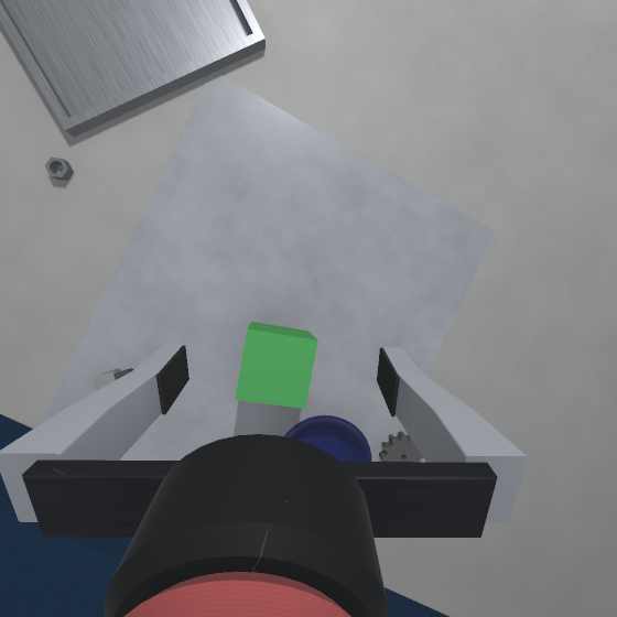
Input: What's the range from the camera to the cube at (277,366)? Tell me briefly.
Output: Roughly 10 inches.
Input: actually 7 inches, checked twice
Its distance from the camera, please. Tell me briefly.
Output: Depth: 7 inches.
